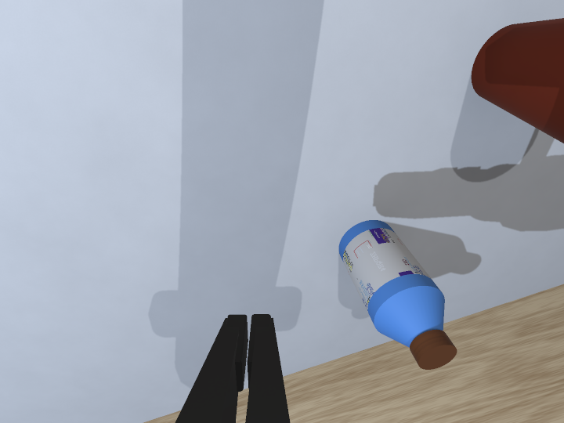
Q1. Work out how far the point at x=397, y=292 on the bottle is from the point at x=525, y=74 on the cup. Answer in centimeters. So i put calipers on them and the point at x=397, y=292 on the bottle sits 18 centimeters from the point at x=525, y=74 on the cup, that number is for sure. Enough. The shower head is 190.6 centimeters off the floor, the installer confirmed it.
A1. 18cm

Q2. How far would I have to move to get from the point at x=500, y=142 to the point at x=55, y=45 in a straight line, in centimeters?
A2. 38.6cm

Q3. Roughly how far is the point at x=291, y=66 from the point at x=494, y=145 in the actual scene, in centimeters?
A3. It comes to 22.1cm.

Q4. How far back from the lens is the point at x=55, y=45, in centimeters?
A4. 21.4cm from the camera.

